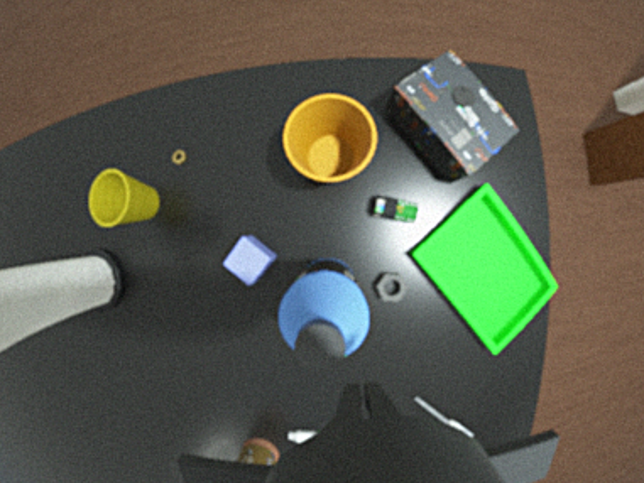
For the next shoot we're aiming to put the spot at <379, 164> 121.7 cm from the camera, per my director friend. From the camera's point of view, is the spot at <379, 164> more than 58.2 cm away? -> no
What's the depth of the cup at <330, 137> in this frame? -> around 37 cm
